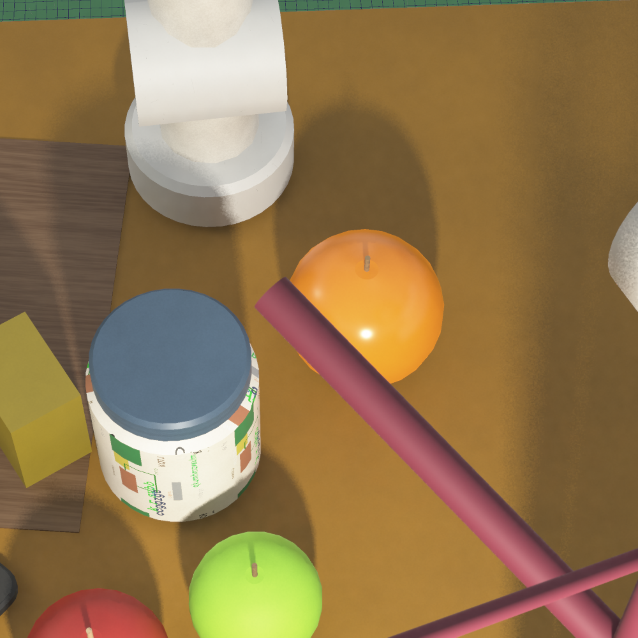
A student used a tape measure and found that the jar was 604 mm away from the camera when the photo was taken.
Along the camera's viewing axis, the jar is 604 mm out.
